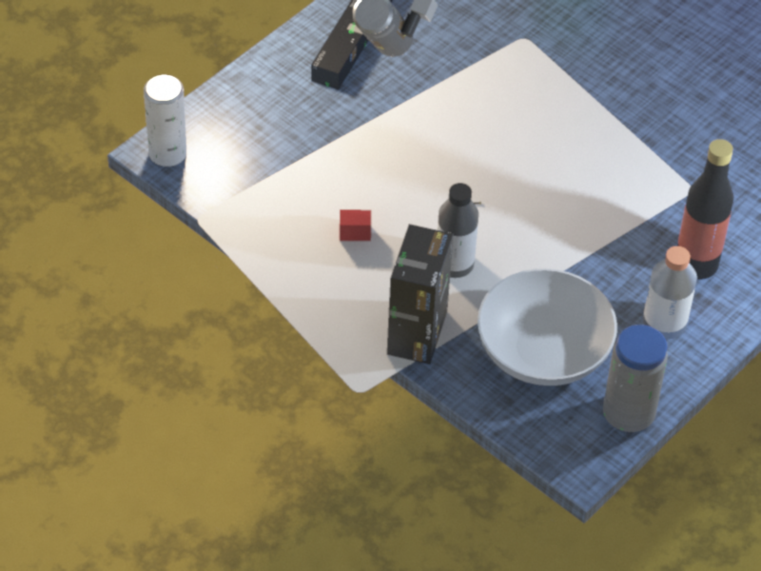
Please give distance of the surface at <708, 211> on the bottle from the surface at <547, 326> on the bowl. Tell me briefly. Roughly 0.26 meters in a straight line.
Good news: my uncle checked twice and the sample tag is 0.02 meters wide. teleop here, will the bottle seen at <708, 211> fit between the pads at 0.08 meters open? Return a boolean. True
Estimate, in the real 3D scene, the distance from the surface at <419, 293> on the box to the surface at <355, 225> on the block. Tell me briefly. Approximately 0.24 meters.
